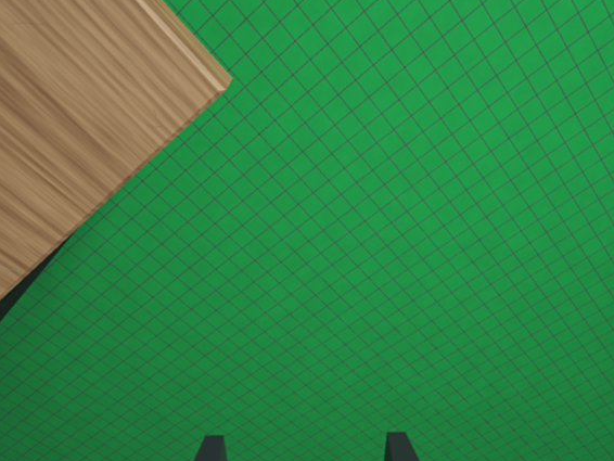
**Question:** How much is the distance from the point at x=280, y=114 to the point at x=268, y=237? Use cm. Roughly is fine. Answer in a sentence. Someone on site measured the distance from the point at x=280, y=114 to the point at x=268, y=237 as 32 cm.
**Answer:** A string stretched from the point at x=280, y=114 to the point at x=268, y=237 would measure 32 cm.

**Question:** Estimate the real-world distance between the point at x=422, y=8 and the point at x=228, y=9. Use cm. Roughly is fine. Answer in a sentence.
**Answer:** The Euclidean distance from the point at x=422, y=8 to the point at x=228, y=9 measures 40 cm.

